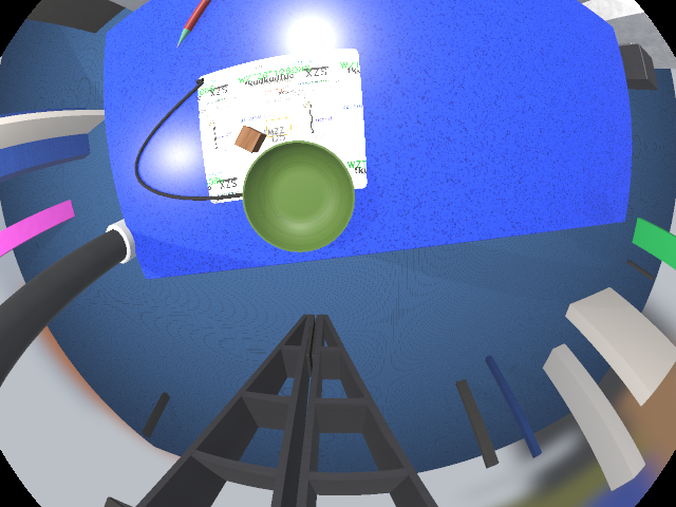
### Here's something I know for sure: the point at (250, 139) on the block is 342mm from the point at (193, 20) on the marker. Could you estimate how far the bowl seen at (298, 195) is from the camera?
453mm

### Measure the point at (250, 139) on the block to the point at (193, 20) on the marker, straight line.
342mm

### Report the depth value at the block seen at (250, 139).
378mm

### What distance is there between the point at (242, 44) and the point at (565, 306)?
2912mm

